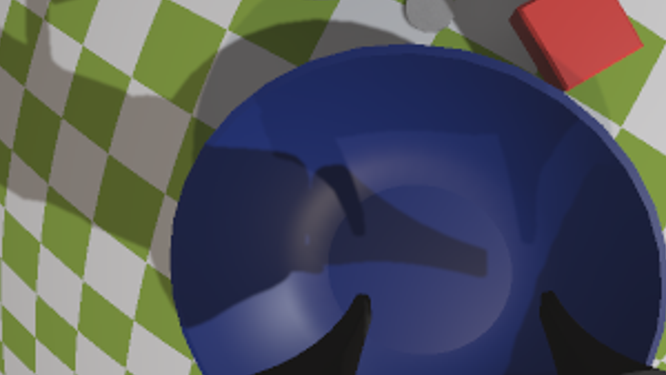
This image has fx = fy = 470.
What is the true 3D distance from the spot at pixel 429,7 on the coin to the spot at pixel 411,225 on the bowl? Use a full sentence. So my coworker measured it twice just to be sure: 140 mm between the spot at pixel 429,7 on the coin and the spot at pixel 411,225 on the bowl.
Measured point to point, the spot at pixel 429,7 on the coin and the spot at pixel 411,225 on the bowl are 140 mm apart.
